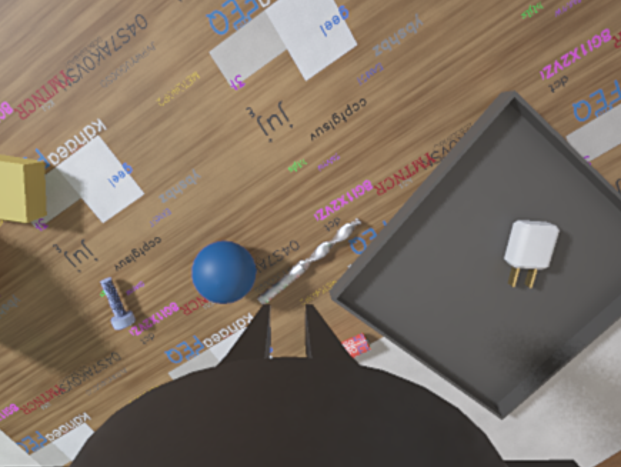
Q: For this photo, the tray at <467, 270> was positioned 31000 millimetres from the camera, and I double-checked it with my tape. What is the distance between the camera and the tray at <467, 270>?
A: I think there's been a mix-up: it looks like 279 millimetres, not 31000 millimetres.
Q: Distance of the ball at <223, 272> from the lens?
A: about 228 millimetres
